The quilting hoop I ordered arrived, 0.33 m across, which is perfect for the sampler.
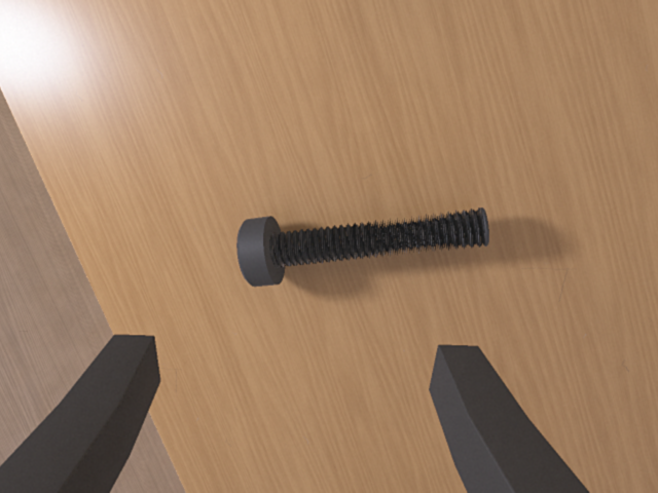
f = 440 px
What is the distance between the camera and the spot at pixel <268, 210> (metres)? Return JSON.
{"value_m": 0.257}
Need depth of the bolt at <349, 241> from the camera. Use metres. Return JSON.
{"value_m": 0.227}
